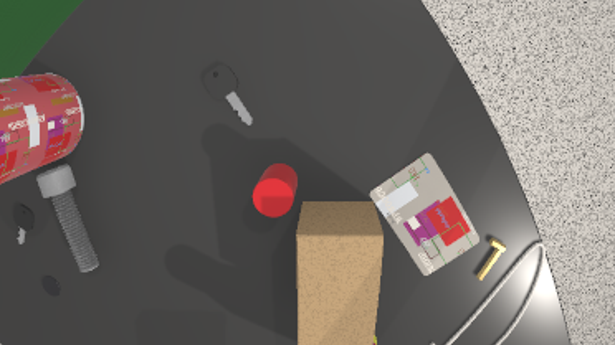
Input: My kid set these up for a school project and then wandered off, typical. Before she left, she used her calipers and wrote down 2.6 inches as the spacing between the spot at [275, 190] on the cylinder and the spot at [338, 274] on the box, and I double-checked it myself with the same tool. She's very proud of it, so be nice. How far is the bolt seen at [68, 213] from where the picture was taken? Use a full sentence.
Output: In camera coordinates, the bolt seen at [68, 213] has a depth of 11.2 inches.
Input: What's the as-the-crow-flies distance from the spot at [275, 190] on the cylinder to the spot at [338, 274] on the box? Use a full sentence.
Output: Measured point to point, the spot at [275, 190] on the cylinder and the spot at [338, 274] on the box are 2.6 inches apart.
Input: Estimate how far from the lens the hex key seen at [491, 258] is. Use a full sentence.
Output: The camera sees the hex key seen at [491, 258] at a depth of 11.5 inches.
